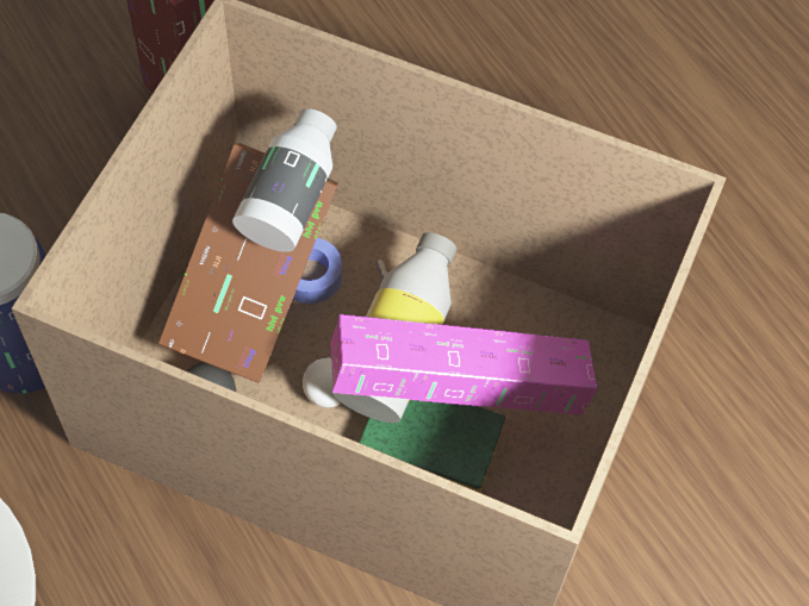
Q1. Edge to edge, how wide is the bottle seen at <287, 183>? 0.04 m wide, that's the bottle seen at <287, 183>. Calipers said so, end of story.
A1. 0.04 m

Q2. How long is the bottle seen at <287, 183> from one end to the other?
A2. ~0.09 m

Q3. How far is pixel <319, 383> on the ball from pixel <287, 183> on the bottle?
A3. ~0.14 m

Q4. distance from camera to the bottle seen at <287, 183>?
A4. ~0.855 m

